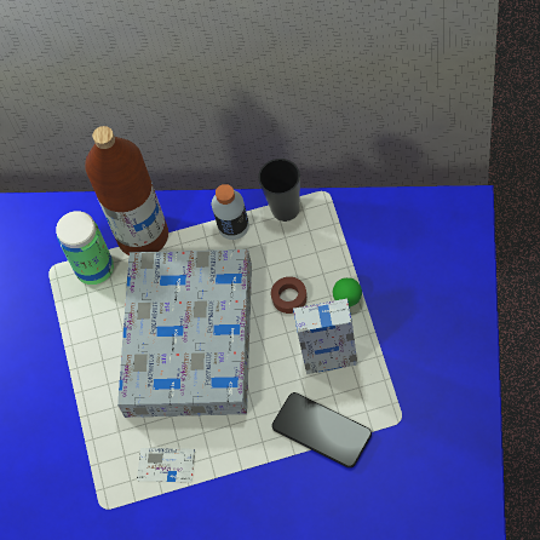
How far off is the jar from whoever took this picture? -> ~2.23 m.
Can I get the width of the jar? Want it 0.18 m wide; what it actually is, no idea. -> ~0.06 m.
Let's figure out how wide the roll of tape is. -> ~0.06 m.
